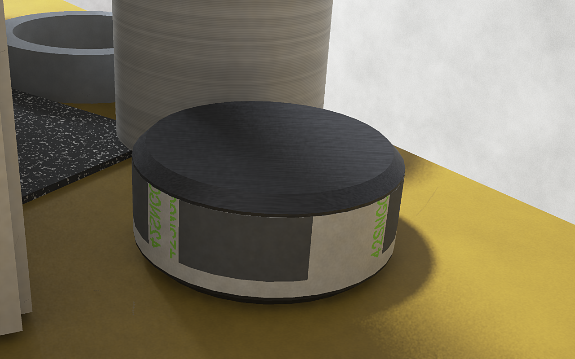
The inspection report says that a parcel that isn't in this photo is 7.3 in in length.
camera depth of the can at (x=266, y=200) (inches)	7.6
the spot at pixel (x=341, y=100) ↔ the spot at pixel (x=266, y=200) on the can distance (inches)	23
